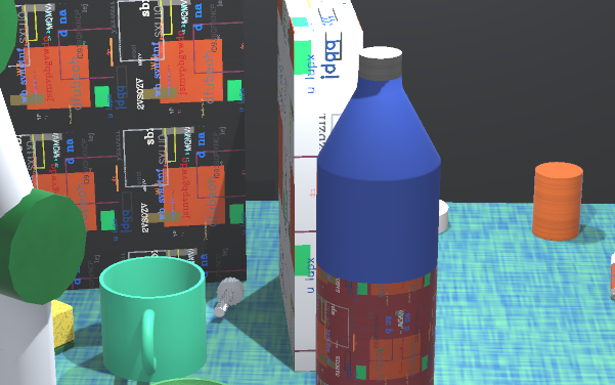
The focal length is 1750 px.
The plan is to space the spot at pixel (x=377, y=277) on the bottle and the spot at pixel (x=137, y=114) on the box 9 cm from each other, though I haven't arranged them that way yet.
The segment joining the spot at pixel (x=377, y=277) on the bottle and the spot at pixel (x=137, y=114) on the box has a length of 40 cm.
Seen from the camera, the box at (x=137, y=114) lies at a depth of 156 cm.
